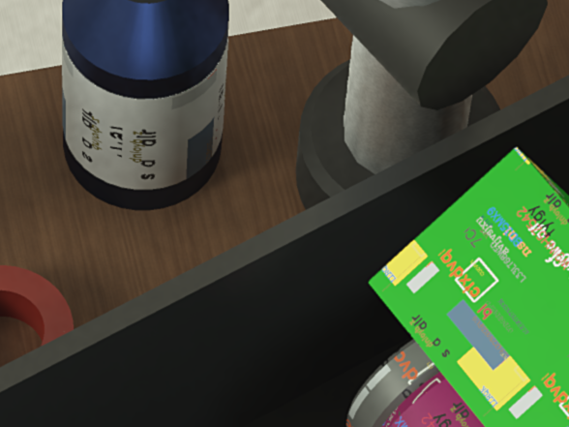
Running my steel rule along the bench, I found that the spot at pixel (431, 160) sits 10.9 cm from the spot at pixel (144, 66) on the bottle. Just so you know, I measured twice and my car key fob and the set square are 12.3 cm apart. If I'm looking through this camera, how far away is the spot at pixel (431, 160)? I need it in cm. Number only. 119.2
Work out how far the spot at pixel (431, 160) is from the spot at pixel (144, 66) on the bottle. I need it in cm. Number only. 10.9
